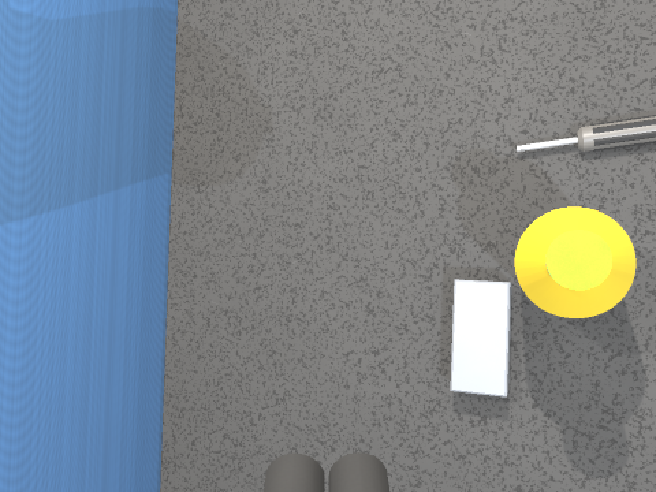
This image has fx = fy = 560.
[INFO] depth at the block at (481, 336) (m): 0.407
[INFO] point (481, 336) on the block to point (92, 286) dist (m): 0.333
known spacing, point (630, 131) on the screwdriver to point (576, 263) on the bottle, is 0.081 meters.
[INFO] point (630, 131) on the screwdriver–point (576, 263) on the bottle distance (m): 0.081
